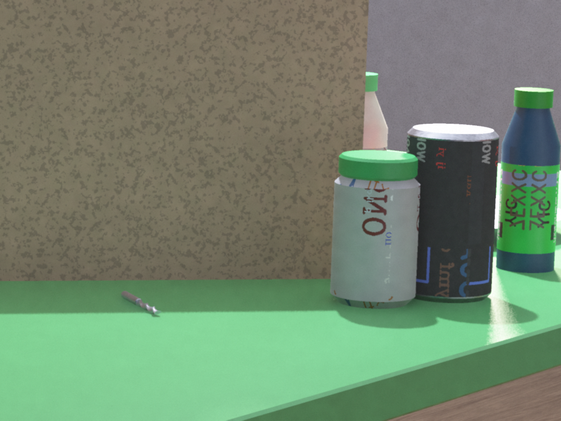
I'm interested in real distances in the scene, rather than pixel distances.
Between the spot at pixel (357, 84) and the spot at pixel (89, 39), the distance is 0.2 metres.
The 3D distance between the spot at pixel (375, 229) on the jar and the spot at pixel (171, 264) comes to 0.18 metres.
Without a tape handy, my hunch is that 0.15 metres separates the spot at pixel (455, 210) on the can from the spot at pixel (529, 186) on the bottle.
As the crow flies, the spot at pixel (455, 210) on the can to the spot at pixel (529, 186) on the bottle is 0.16 metres.
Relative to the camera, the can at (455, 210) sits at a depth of 1.72 metres.
